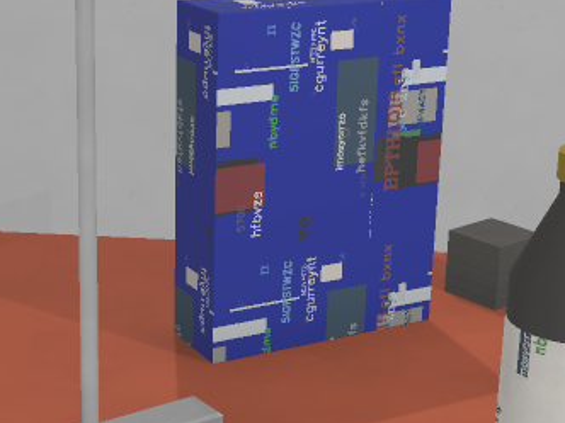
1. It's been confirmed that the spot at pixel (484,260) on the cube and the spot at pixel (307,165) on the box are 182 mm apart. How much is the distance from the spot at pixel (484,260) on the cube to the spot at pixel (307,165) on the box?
182 mm.
